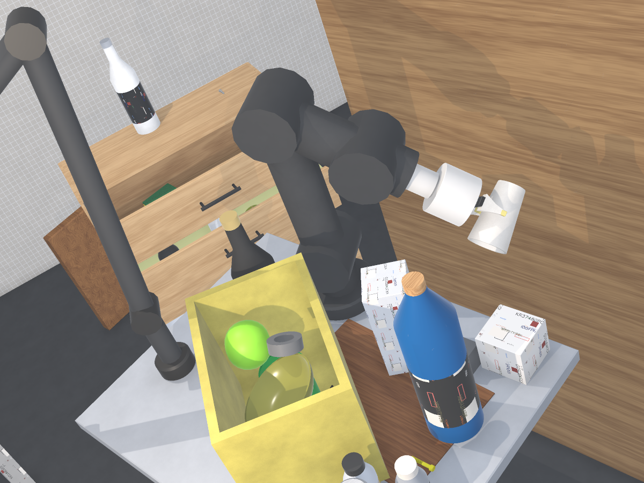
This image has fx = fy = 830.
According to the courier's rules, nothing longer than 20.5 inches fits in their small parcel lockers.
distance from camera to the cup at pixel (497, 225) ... 51.1 inches.
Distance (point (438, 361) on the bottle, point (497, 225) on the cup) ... 11 inches.
